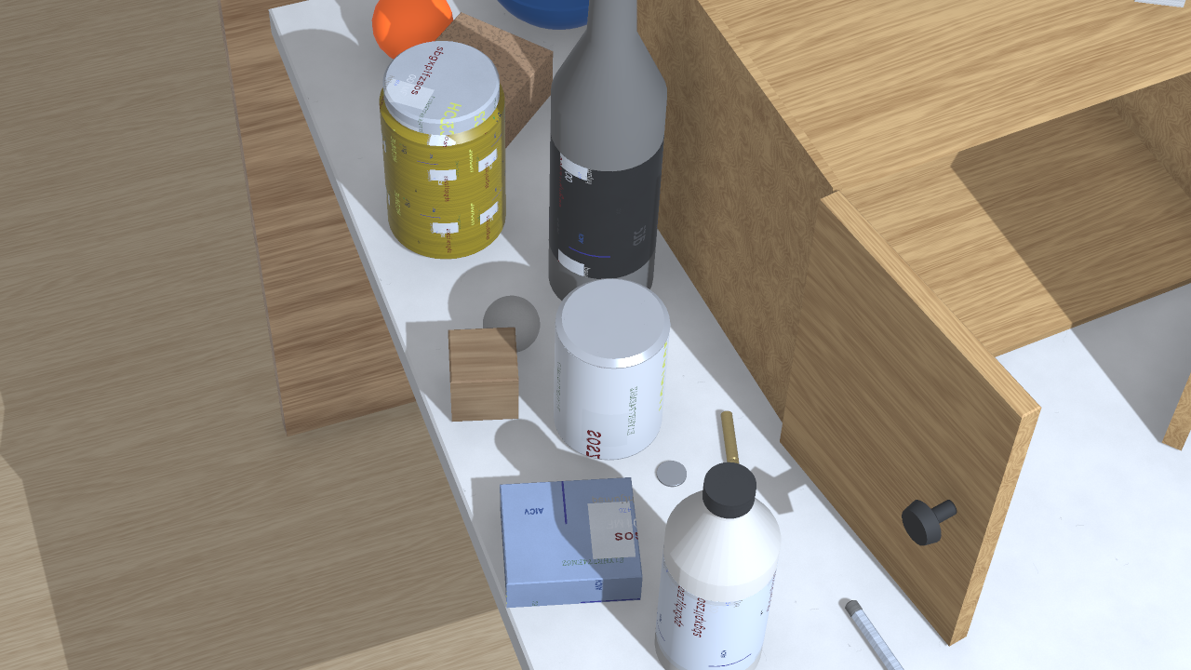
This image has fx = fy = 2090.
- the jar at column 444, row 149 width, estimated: 0.3 feet
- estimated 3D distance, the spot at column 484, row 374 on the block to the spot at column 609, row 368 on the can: 0.4 feet
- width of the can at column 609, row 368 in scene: 0.2 feet
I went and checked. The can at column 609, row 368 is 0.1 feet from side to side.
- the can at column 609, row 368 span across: 0.1 feet
